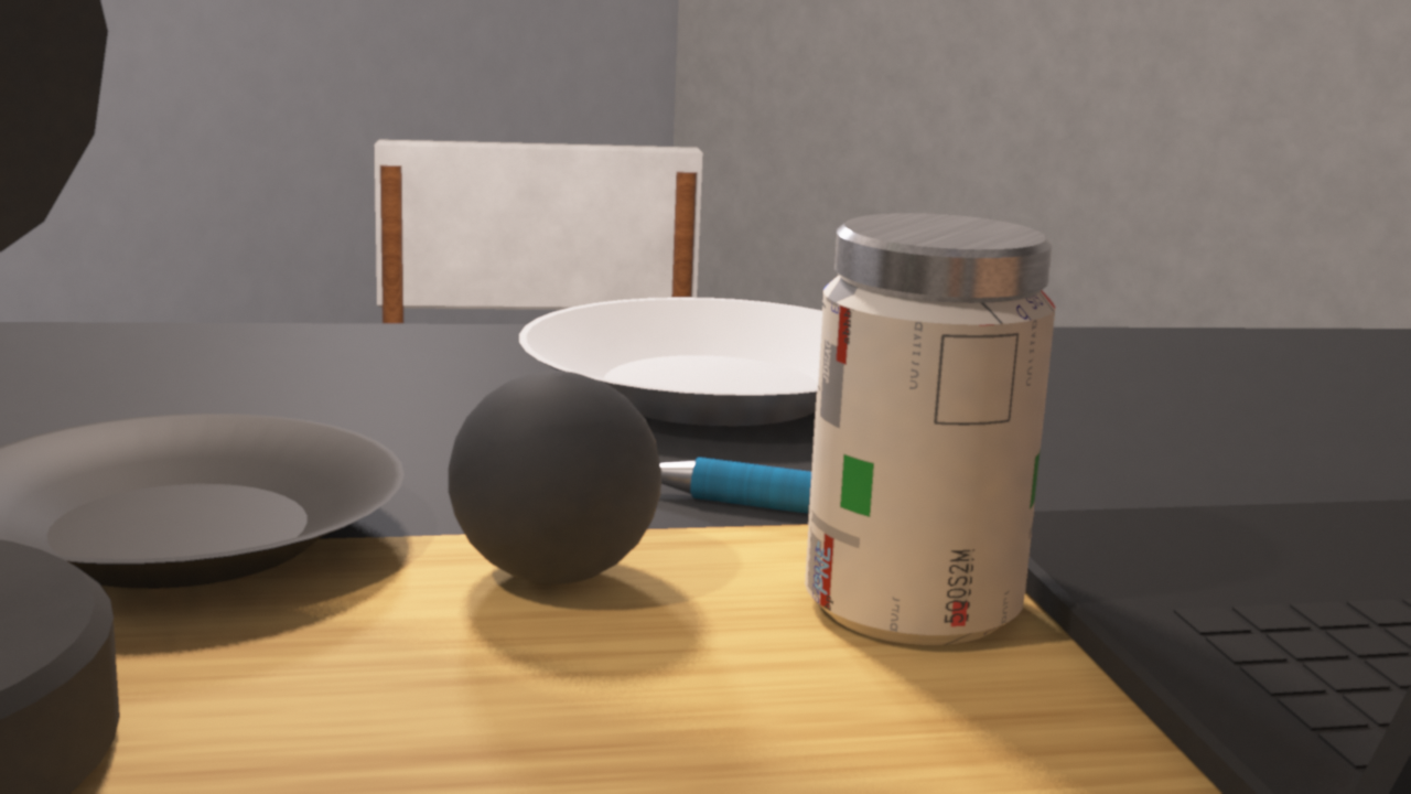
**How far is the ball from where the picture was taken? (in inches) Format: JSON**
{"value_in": 18}

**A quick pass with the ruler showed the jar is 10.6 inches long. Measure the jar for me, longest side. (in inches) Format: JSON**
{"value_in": 10.6}

